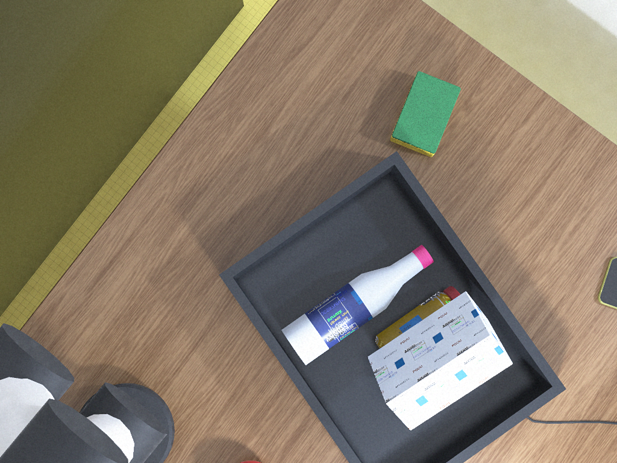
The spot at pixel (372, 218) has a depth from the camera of 1.6 m.
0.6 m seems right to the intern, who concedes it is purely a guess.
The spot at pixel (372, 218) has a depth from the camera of 1.6 m.
